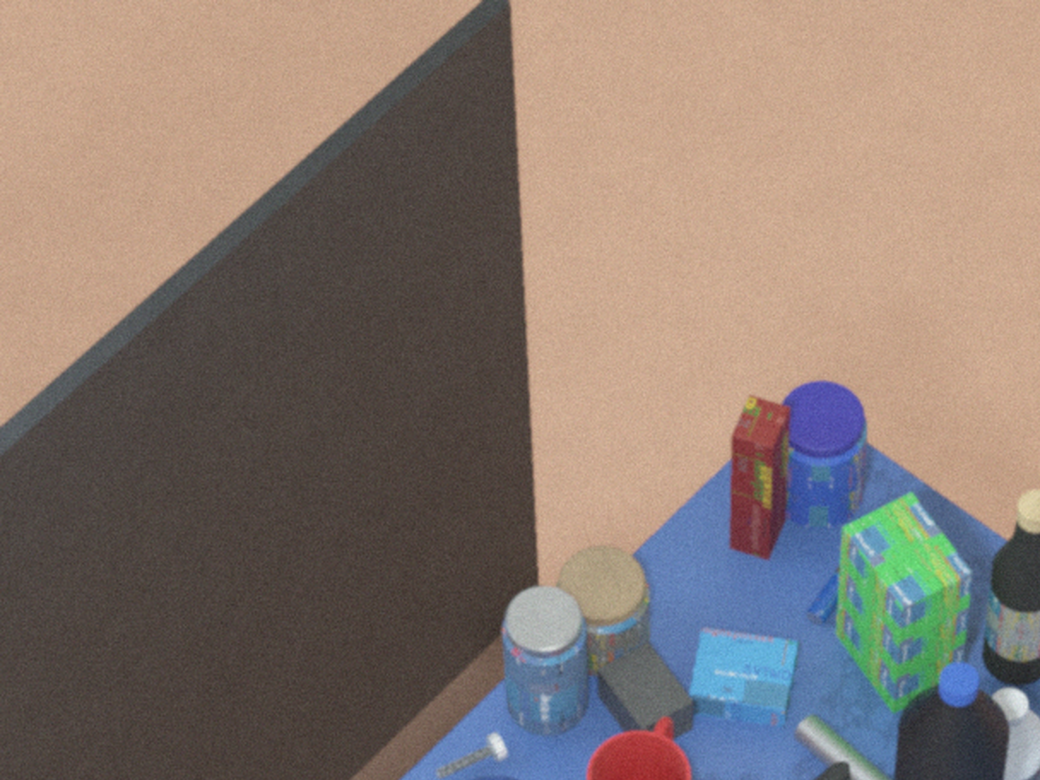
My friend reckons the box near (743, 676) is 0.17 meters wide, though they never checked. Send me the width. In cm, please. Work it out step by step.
Depth ~ 375.0 cm
Edge pixels: (692, 670), (791, 684)
Size in the image = sqrt((791 - 692)**2 + (684 - 670)**2) = 100 px
Focal length ~ 4440 px
Physical size = depth * size in the image / focal length = 375.0 * 100 / 4440 = 8.4 cm
